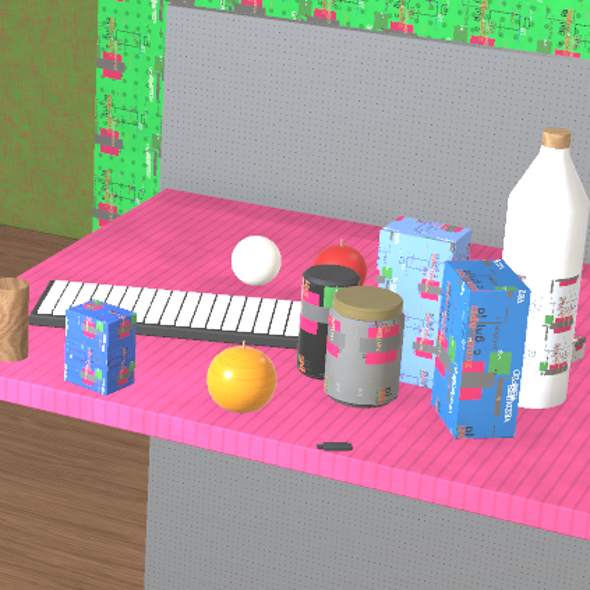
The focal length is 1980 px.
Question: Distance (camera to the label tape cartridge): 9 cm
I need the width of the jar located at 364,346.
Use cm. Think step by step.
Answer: Depth: about 219.8 cm
Edges: (326, 344), (400, 349)
Apparent size = sqrt((400 - 326)^2 + (349 - 344)^2) = 74 px
True size = depth * apparent size / focal length = 219.8 * 74 / 1980 = 8.2 cm
